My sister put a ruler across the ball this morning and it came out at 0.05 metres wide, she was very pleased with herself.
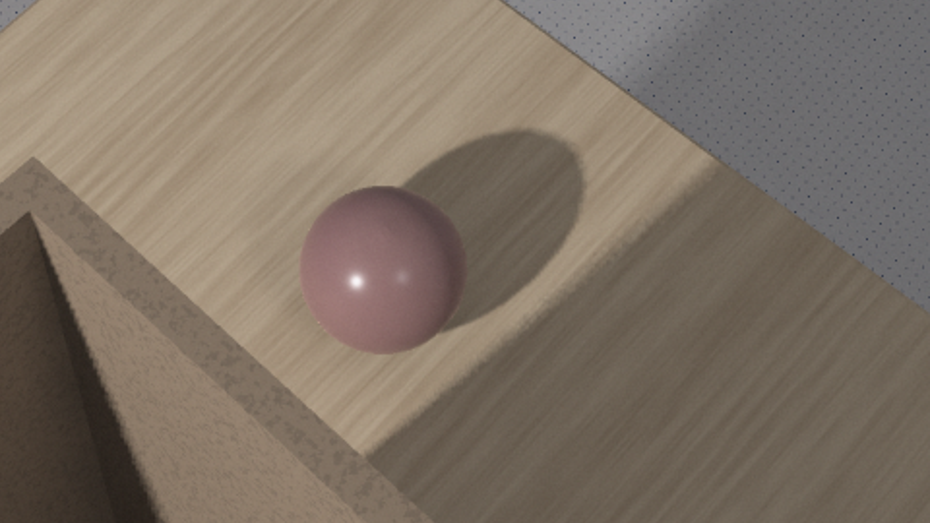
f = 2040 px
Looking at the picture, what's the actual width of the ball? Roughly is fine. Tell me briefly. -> Edge to edge, the ball spans 0.05 metres.
